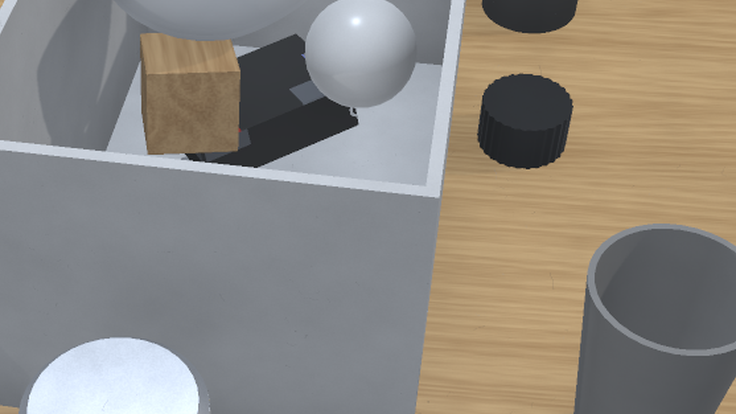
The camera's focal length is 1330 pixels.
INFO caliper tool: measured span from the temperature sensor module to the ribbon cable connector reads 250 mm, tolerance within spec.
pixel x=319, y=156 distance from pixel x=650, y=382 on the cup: 281 mm.
